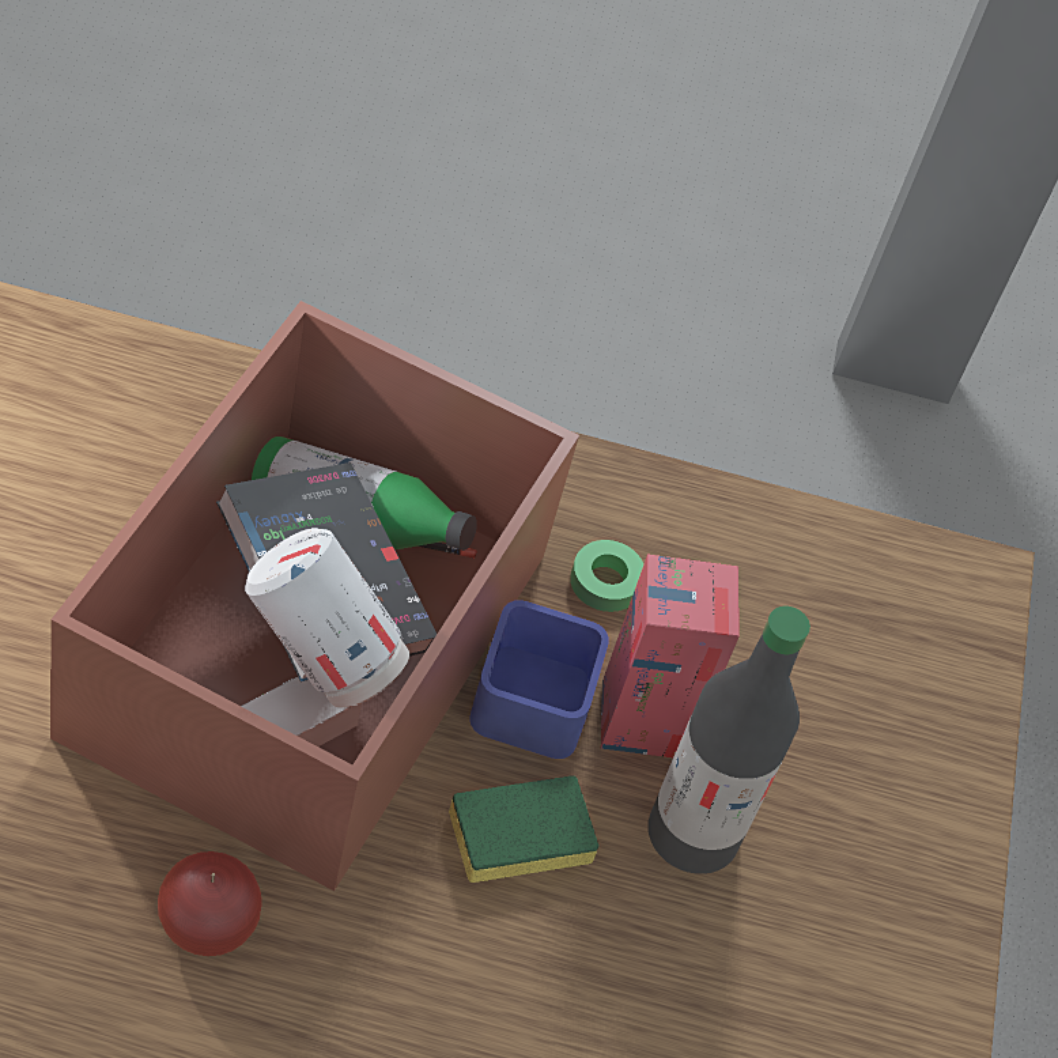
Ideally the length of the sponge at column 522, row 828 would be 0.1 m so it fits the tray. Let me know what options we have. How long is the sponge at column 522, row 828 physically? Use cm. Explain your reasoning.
Distance from the camera ≈ 184.6 cm
Endpoints: (457, 839), (589, 817)
Span in pixels = √((589 − 457)² + (839 − 817)²) = 134 px
Focal length ≈ 2350 px
Actual span = distance from the camera × span in pixels ÷ focal length = 184.6 × 134 ÷ 2350 = 10.5 cm
